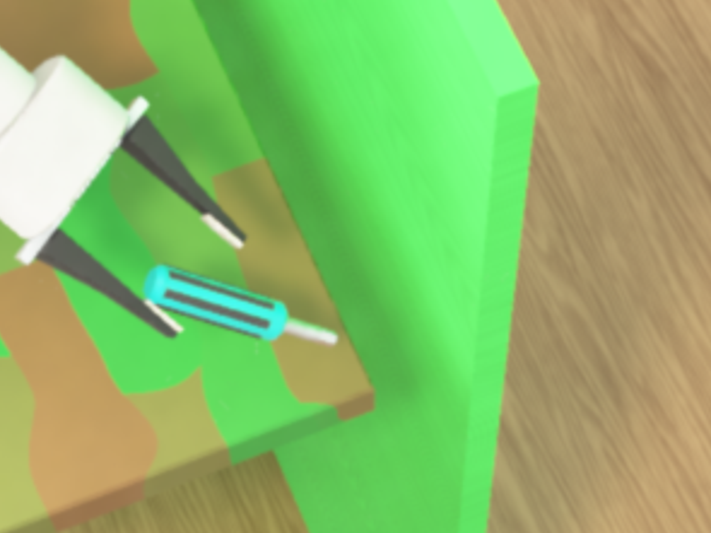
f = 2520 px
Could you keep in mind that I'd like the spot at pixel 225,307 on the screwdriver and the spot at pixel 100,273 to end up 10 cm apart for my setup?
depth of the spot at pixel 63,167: 124 cm
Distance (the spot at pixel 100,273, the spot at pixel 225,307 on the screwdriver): 7 cm
